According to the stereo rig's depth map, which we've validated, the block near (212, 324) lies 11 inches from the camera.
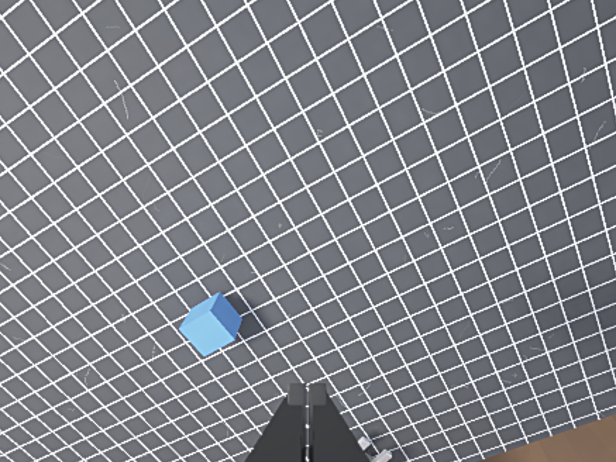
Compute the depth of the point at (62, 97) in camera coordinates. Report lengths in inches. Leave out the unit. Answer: 10
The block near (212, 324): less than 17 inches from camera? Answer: yes
